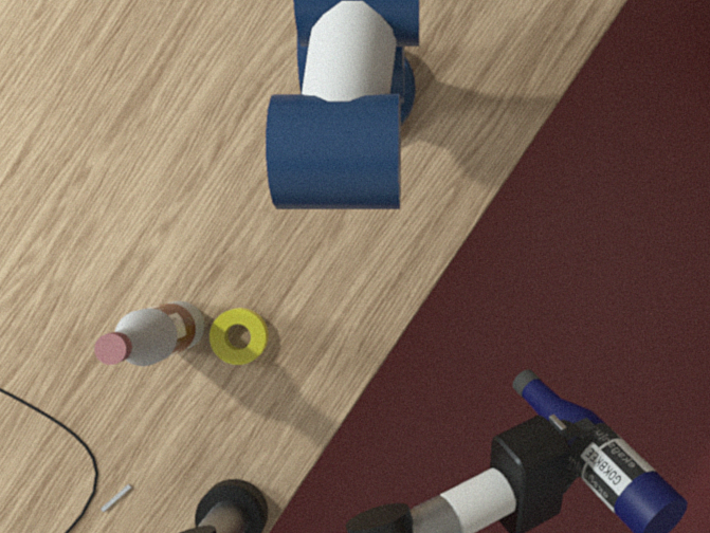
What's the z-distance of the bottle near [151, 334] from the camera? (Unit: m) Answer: 0.88 meters.
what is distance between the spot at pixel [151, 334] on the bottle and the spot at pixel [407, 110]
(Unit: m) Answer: 0.384 meters.
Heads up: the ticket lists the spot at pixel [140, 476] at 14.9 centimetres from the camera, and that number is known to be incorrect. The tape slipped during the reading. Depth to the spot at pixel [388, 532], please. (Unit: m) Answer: 0.77 meters.
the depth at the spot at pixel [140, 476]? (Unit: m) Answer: 1.056 meters.
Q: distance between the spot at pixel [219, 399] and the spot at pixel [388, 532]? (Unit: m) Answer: 0.348 meters.
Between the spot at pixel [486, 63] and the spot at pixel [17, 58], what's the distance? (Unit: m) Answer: 0.566 meters.
